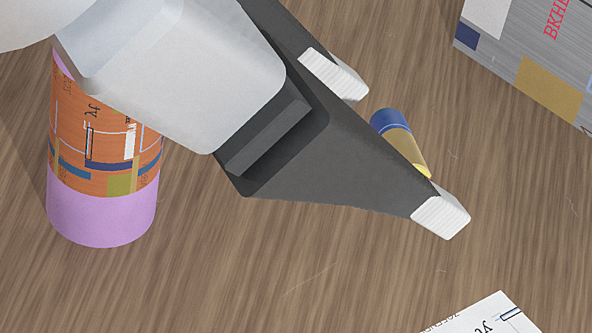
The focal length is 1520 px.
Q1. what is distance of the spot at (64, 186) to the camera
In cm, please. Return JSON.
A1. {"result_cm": 79.1}

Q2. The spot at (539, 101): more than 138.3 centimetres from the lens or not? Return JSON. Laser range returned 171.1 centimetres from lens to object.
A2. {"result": true}

